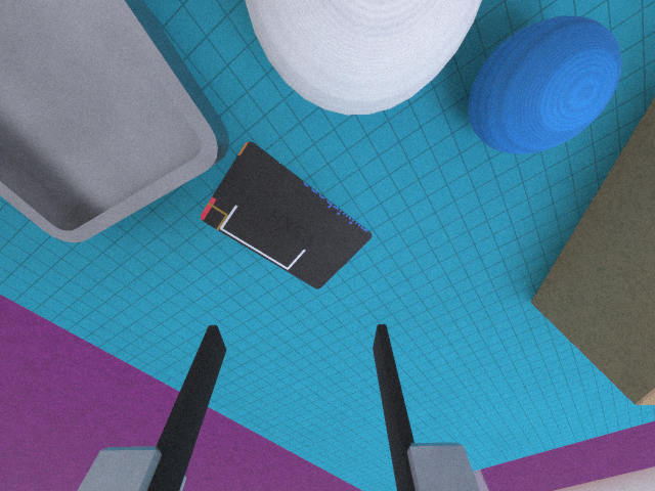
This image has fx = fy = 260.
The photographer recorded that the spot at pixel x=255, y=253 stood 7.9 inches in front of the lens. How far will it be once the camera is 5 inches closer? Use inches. 2.9
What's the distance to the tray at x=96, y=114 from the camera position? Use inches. 5.7
